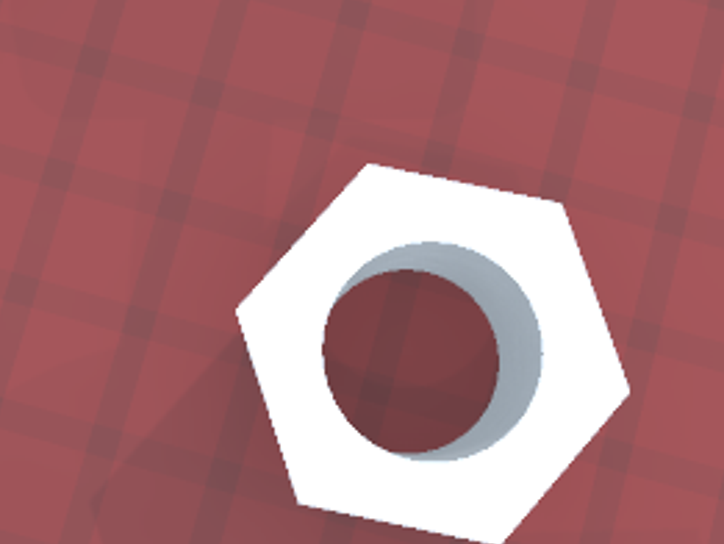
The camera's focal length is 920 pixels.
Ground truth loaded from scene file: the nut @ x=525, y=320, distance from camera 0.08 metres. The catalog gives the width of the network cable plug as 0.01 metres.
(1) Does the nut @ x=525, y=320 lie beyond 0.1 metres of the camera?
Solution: no
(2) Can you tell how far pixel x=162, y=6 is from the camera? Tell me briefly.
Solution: Depth: 0.09 metres.
